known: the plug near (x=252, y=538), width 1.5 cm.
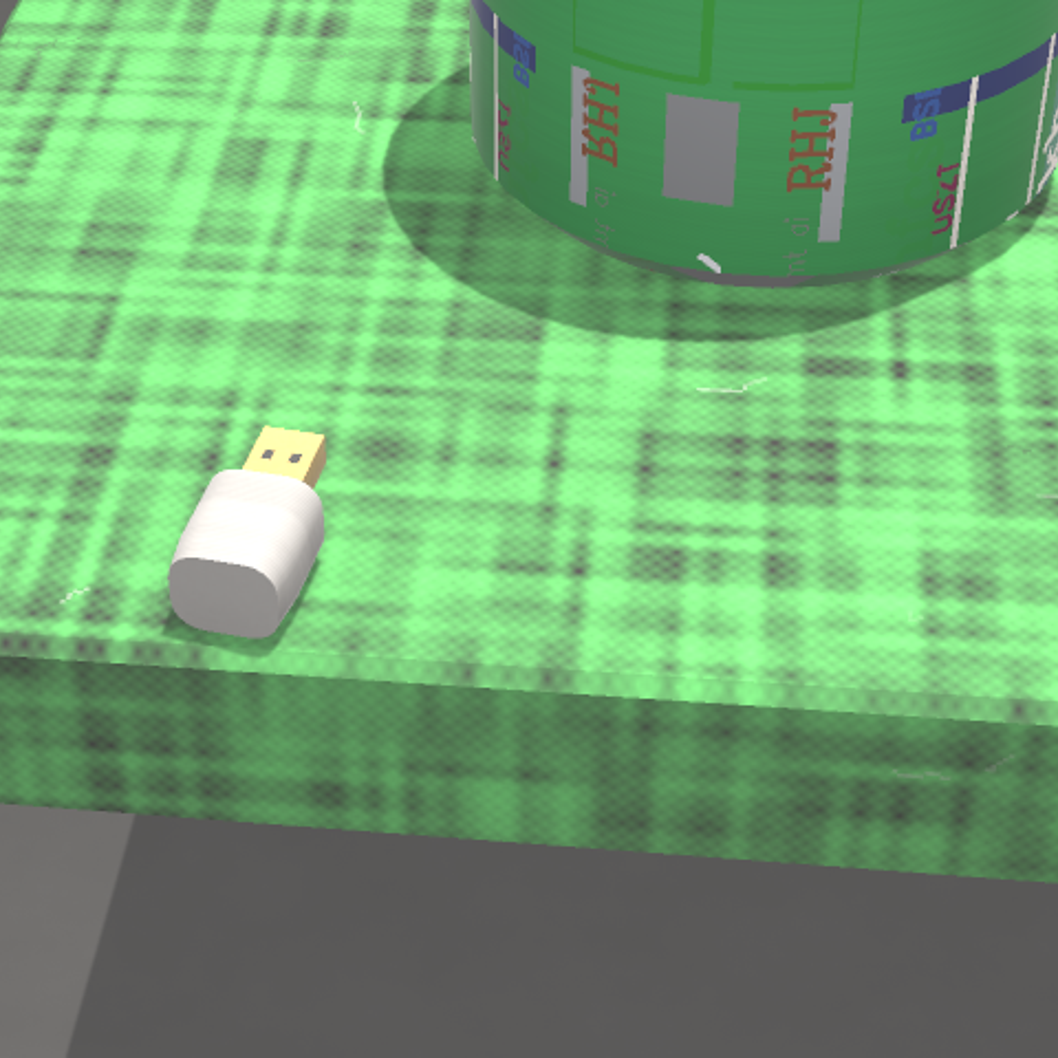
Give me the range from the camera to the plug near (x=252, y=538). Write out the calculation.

True size ≈ 1.5 cm (from the question)
Edge pixels: (199, 503), (315, 557)
Size in pixels = sqrt((315 - 199)^2 + (557 - 503)^2) = 128 px
Focal length ≈ 2510 px
Depth = focal length * true size / size in pixels = 2510 * 1.5 / 128 = 29.4 cm
